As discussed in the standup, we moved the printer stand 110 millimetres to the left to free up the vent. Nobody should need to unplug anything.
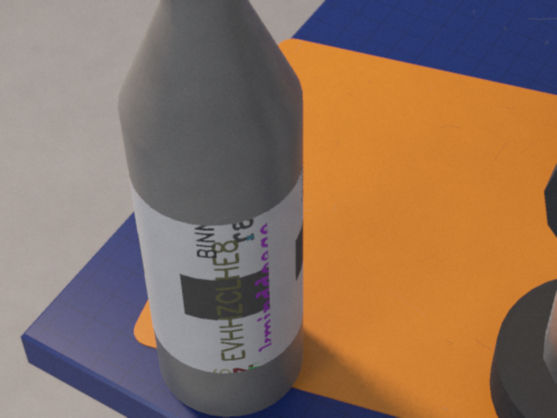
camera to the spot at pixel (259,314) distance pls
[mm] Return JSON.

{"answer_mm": 555}

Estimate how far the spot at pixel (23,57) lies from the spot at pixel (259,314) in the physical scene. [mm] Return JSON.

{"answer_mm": 1399}

